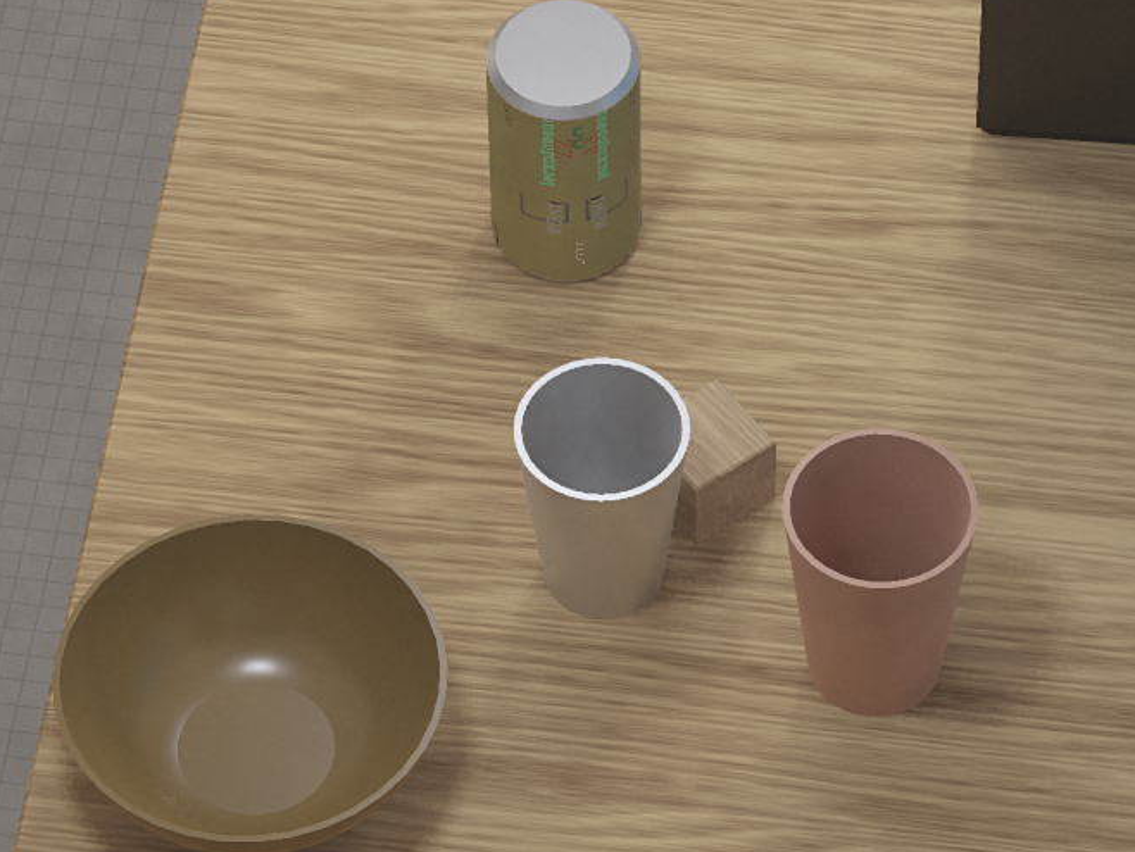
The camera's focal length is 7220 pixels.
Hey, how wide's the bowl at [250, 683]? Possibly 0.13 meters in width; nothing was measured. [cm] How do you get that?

Distance from the camera ~ 298.4 cm
Opposite edges: (82, 599), (415, 765)
Apparent size = sqrt((415 - 82)**2 + (765 - 599)**2) = 372 px
Real size = distance from the camera * apparent size / focal length = 298.4 * 372 / 7220 = 15.4 cm
